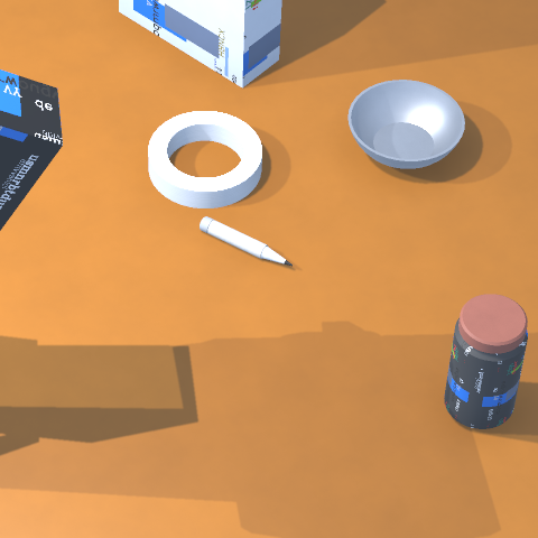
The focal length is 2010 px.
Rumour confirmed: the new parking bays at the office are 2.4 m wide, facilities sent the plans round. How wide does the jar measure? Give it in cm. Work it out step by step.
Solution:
Depth ≈ 174.5 cm
Edge pixels: (451, 354), (521, 368)
Size in pixels = √((521 − 451)² + (368 − 354)²) = 71 px
Actual size = depth × size in pixels / focal length = 174.5 × 71 / 2010 = 6.2 cm
